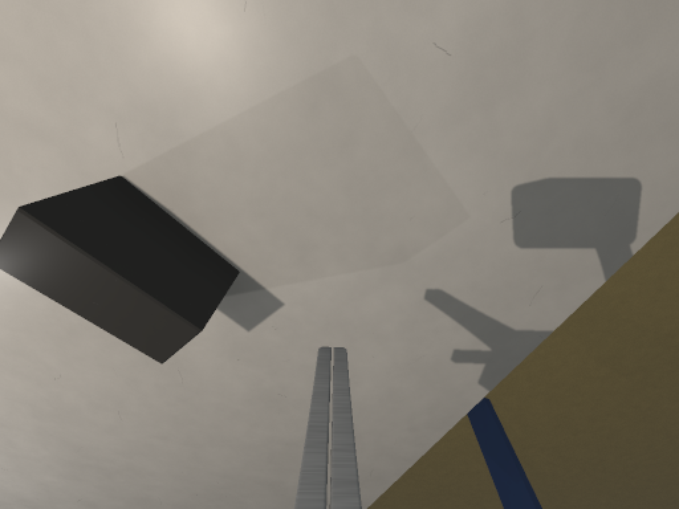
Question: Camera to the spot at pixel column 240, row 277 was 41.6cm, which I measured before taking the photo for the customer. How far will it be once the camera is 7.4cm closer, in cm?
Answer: 34.2

